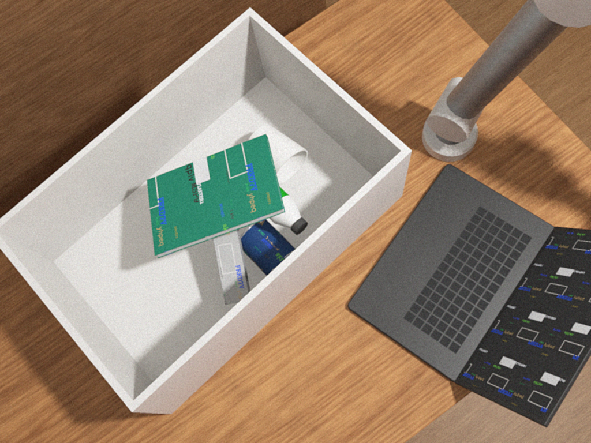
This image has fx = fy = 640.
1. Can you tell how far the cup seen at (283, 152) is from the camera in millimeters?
1211 millimetres
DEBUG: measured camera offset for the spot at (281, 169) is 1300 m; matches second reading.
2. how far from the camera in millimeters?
About 1288 millimetres, going by the photo. Is 1300 m a typo?
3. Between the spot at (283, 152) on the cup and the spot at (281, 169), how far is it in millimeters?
81 millimetres
